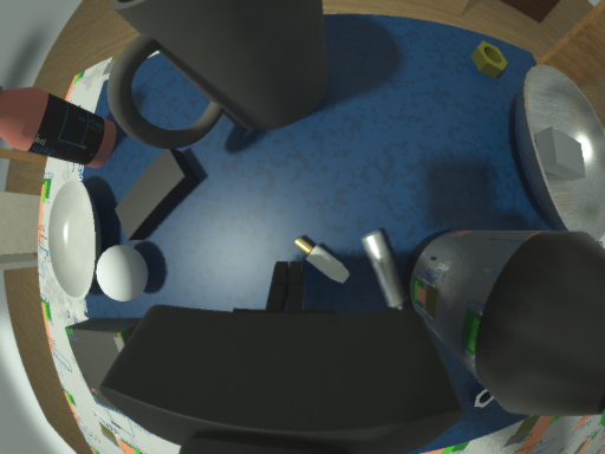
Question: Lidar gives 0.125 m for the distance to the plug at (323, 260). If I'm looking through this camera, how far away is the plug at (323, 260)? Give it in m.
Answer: 0.125 m

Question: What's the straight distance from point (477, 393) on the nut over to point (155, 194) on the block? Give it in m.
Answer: 0.264 m

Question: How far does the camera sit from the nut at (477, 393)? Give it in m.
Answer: 0.111 m

